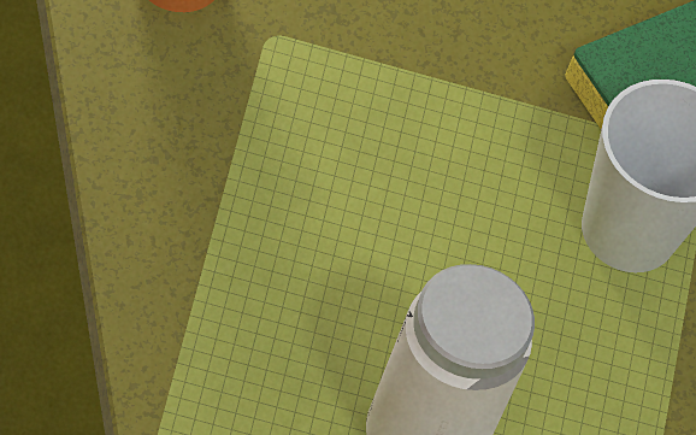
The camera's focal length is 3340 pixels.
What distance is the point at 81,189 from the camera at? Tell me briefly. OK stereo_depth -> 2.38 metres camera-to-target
2.38 metres.
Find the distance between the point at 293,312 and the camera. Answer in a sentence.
The camera is 2.36 metres from the point at 293,312.
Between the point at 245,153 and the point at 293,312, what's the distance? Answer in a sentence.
It comes to 0.13 metres.
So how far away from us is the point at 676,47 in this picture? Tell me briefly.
2.49 metres.
